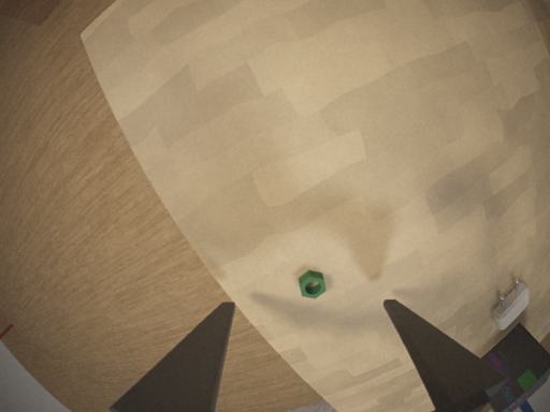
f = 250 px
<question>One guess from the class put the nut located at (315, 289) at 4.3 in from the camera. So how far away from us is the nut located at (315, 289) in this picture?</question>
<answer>Approximately 4.8 in</answer>
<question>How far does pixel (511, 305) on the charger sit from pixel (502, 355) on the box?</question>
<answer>Approximately 3.3 in</answer>
